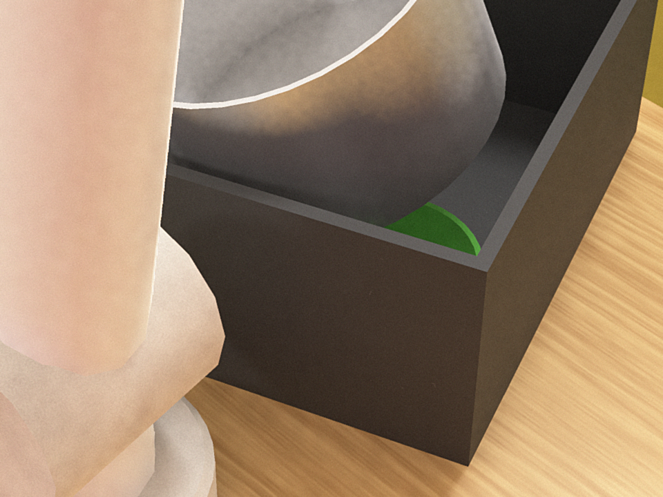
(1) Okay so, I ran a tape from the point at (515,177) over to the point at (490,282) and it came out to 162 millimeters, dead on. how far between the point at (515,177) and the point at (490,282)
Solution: 162 millimeters
